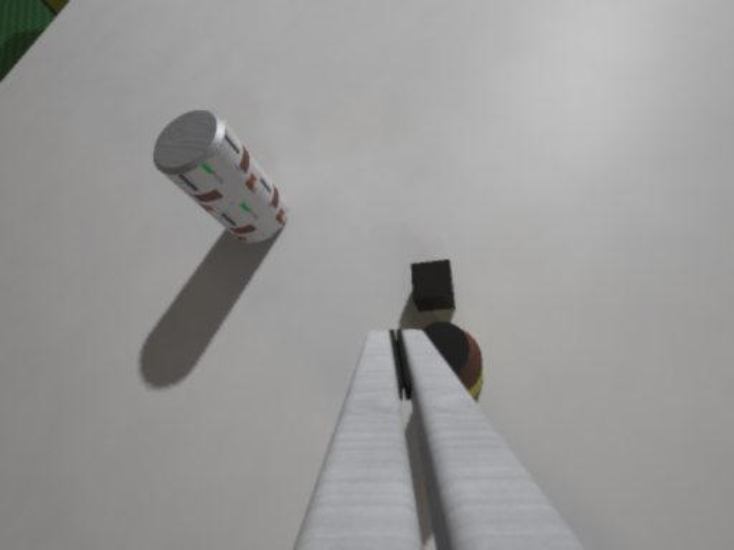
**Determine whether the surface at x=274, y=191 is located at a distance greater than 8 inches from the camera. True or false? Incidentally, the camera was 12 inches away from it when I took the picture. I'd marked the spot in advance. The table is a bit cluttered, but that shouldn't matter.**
true

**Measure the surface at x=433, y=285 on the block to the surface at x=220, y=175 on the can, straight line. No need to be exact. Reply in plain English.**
From the surface at x=433, y=285 on the block to the surface at x=220, y=175 on the can it is 6 inches.

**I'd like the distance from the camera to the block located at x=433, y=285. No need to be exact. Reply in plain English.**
The distance between the lens and the block located at x=433, y=285 is 10 inches.

